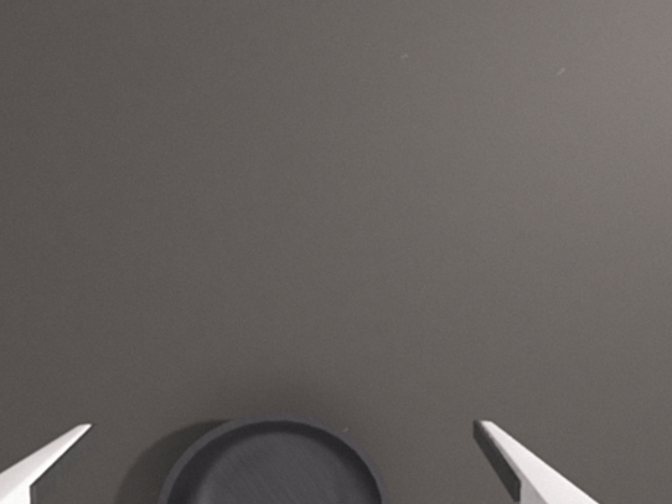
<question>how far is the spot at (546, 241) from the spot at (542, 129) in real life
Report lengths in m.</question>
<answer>0.041 m.</answer>
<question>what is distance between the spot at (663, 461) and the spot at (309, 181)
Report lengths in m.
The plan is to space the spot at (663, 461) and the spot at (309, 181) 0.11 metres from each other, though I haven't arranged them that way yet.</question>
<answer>0.181 m.</answer>
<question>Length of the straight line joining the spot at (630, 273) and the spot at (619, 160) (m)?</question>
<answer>0.043 m.</answer>
